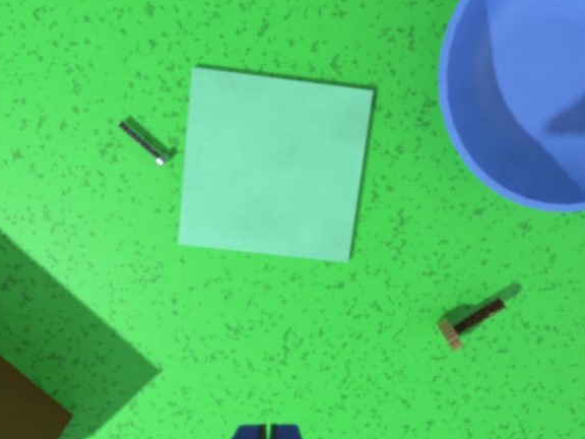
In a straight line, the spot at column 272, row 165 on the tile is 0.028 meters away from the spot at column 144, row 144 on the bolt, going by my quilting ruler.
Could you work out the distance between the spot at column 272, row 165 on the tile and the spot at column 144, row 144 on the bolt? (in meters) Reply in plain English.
It comes to 0.028 meters.
